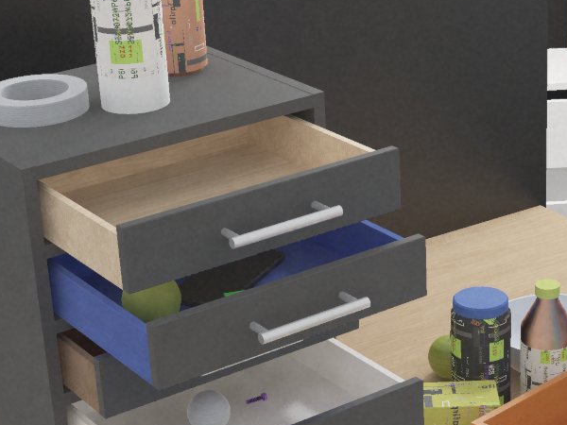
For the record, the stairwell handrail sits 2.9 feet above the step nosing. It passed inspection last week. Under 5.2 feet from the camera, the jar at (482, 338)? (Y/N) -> N
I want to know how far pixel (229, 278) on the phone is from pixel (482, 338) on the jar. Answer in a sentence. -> A straight line from pixel (229, 278) on the phone to pixel (482, 338) on the jar would be 1.2 feet long.
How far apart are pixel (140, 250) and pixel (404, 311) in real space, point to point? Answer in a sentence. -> The direct distance between pixel (140, 250) and pixel (404, 311) works out to 2.7 feet.
